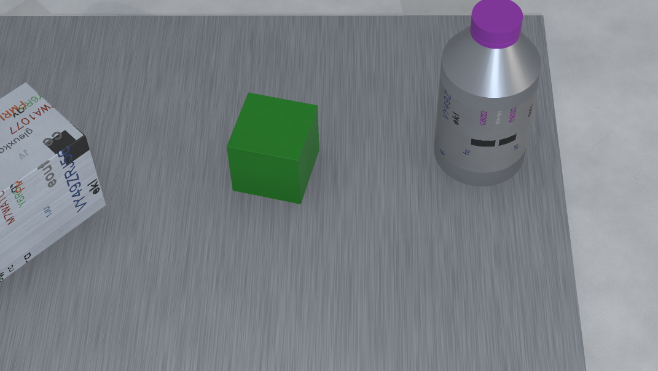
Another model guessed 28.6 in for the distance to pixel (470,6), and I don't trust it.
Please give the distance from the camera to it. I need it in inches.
~34.7 in
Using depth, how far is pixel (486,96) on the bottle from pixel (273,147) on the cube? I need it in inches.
~5.4 in
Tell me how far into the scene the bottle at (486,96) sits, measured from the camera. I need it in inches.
~27.8 in
